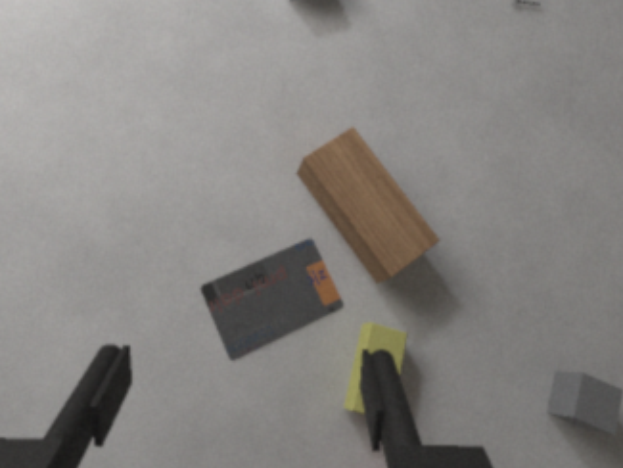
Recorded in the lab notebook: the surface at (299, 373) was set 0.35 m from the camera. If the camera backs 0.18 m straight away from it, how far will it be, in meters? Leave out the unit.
0.53
